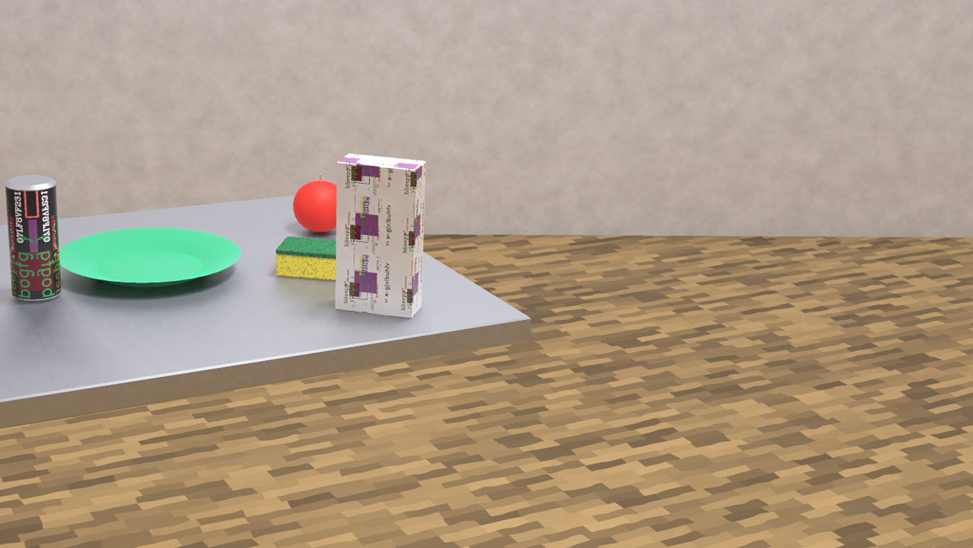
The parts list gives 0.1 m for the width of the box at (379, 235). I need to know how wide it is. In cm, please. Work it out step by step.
True span = 10.0 cm (given)
There's nothing to calculate: the width is 10.0 cm.
